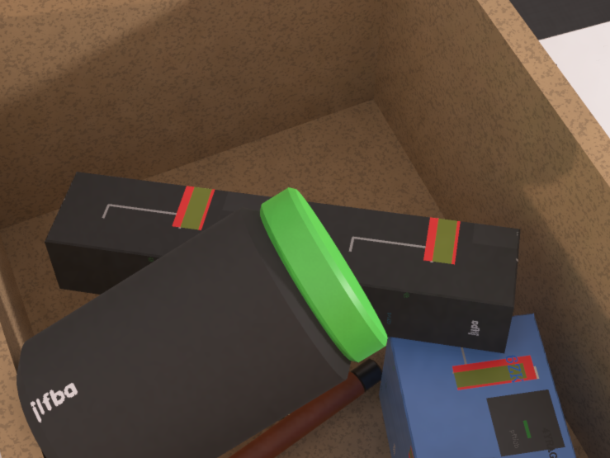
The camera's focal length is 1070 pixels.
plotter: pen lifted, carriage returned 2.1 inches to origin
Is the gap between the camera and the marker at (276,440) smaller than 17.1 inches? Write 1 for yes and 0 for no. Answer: 0
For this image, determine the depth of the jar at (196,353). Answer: I'd say 13.8 inches.
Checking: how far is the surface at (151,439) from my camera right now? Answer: That's 14 inches.
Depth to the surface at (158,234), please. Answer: 19 inches from the camera.
